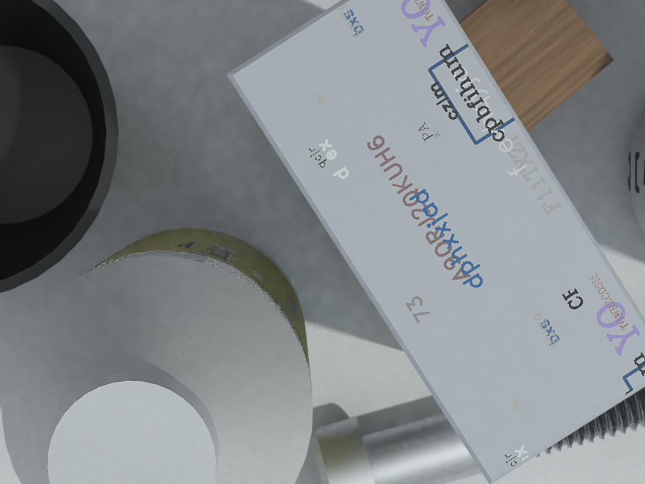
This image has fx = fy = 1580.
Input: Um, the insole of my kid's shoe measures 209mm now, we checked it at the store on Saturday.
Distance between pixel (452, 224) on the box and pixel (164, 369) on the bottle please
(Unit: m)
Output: 0.063 m
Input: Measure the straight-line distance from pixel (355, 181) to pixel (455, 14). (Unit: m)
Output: 0.191 m
